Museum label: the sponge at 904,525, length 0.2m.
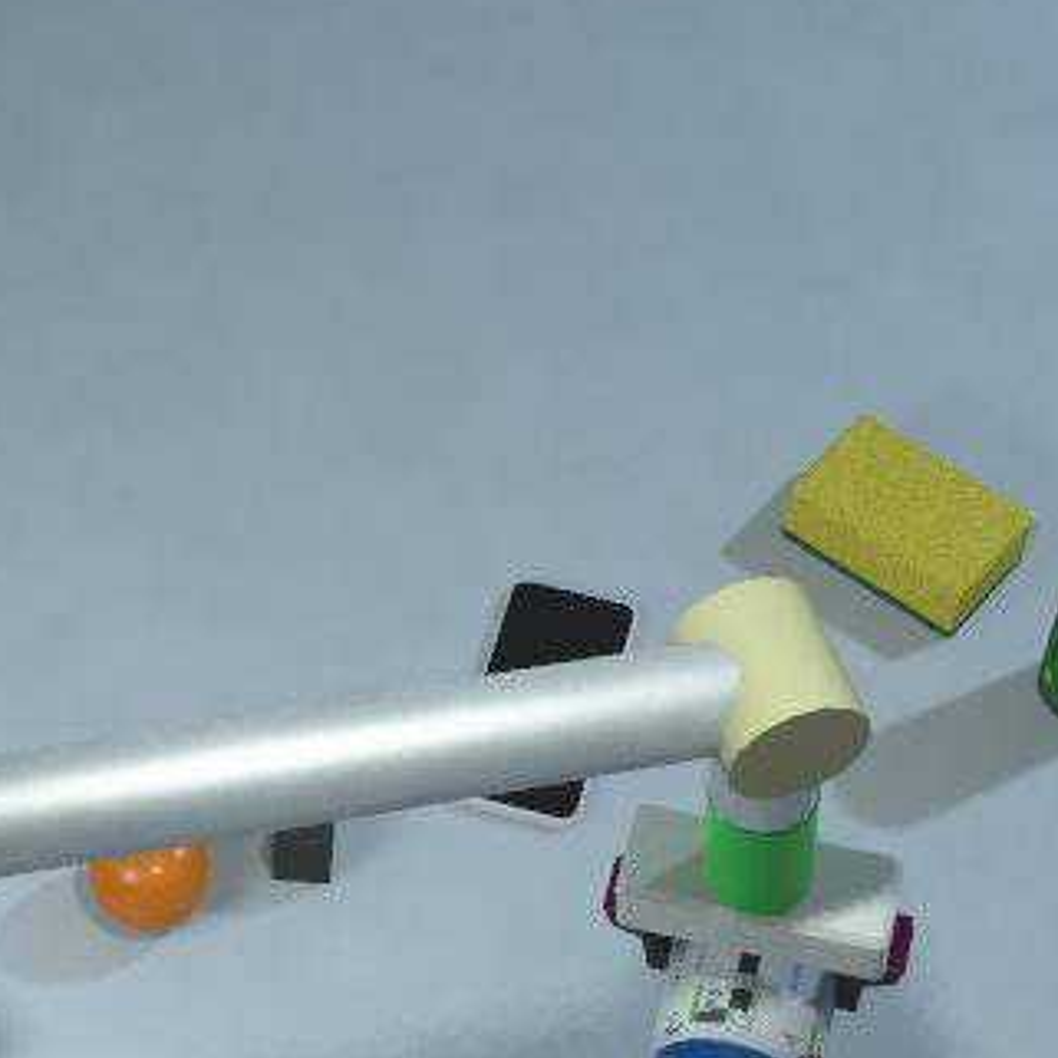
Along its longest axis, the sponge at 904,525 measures 0.2m.
